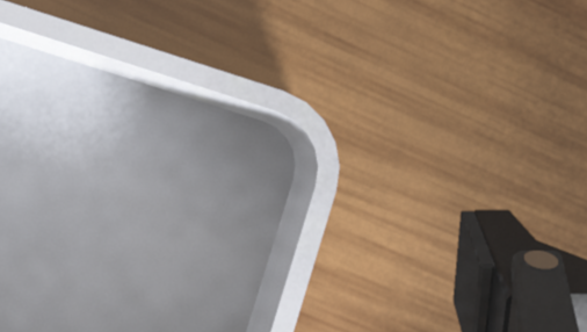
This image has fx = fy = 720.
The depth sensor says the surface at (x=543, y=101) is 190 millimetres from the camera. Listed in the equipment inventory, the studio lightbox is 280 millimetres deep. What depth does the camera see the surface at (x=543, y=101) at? 190 millimetres
